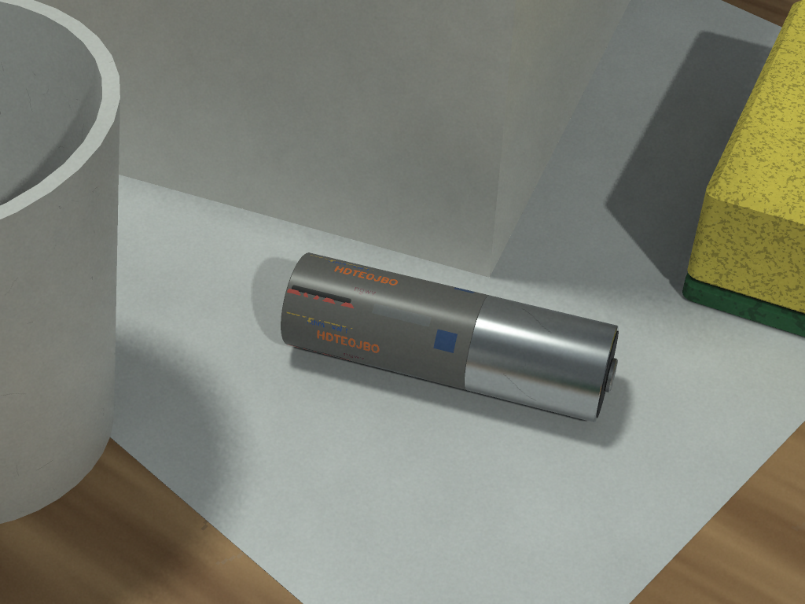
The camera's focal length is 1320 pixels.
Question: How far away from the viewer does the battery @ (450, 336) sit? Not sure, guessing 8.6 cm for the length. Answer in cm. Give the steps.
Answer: Real span ≈ 7.1 cm
Edge pixels: (286, 294), (614, 376)
Apparent span = √((614 − 286)² + (376 − 294)²) = 338 px
Depth = focal length × real span / apparent span = 1320 × 7.1 / 338 = 27.7 cm
